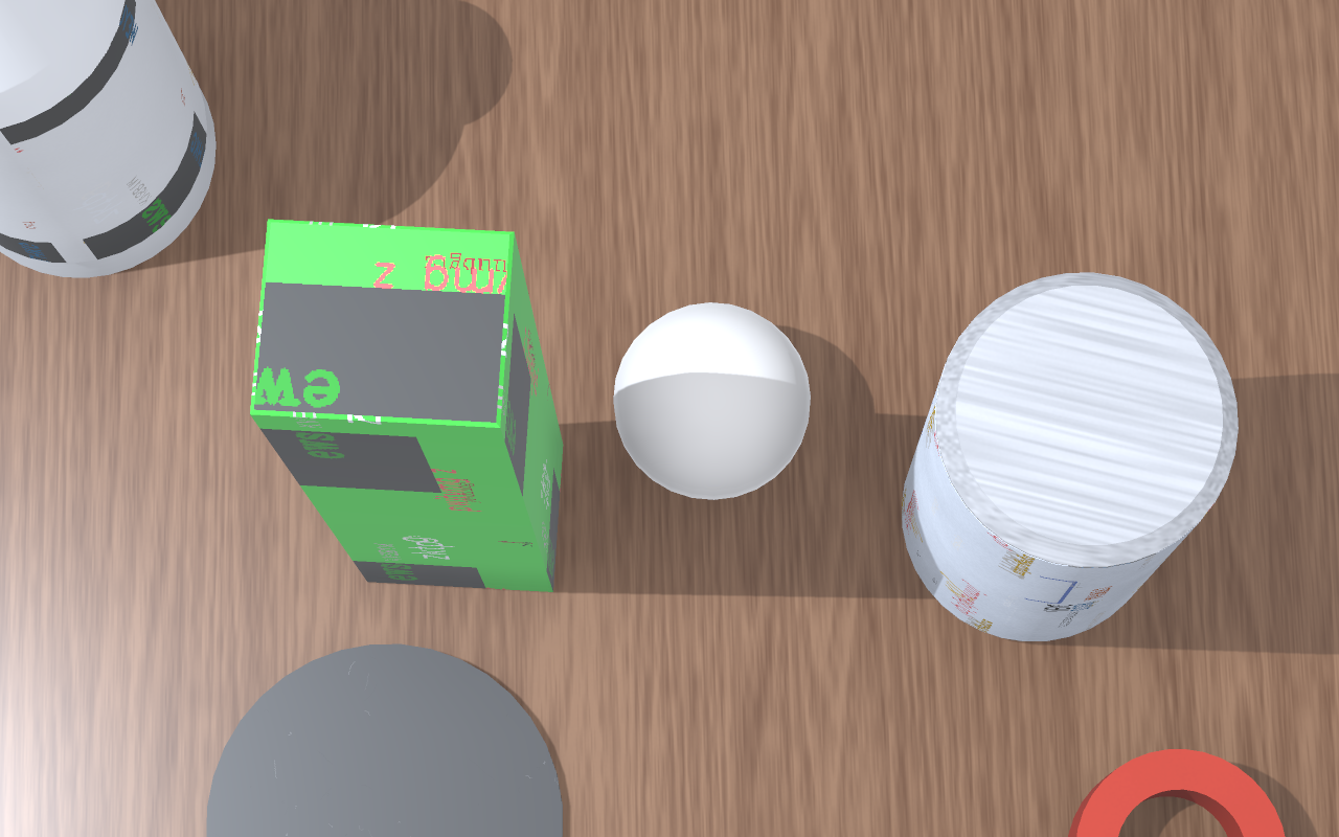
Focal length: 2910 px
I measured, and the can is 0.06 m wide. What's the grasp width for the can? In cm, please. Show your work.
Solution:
Physical size = 6.0 cm (from the question)
No estimate is needed, so the answer is 6.0 cm.
